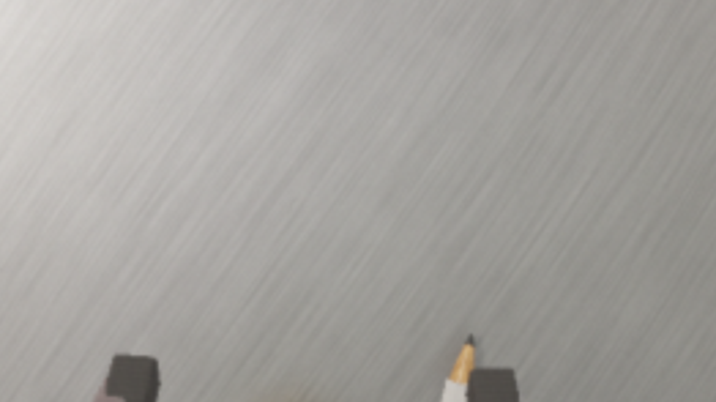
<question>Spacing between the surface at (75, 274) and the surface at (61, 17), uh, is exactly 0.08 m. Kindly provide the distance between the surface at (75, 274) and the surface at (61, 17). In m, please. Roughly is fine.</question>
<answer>0.08</answer>
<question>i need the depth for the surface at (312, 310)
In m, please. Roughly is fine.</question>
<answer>0.26</answer>
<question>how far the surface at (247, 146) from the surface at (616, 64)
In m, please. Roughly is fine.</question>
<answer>0.12</answer>
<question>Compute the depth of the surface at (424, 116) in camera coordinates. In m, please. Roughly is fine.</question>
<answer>0.26</answer>
